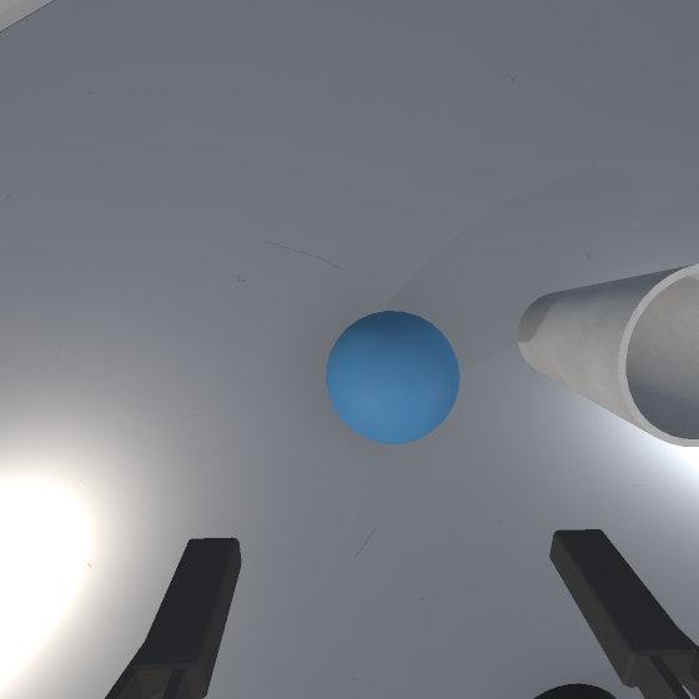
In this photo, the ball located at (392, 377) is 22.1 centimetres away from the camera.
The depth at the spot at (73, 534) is 29.3 centimetres.
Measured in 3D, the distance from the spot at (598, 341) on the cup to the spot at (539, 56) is 20.4 centimetres.
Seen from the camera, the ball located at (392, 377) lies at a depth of 22.1 centimetres.
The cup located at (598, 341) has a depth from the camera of 20.8 centimetres.
